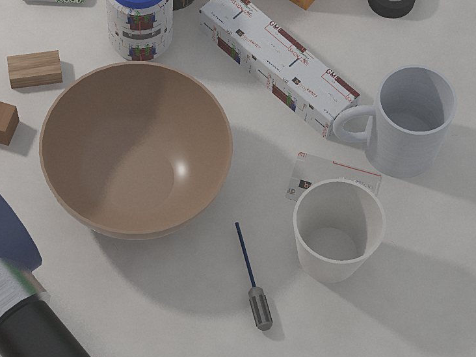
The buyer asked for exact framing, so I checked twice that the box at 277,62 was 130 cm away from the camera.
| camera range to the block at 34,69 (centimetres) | 132 |
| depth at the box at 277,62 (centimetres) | 130 |
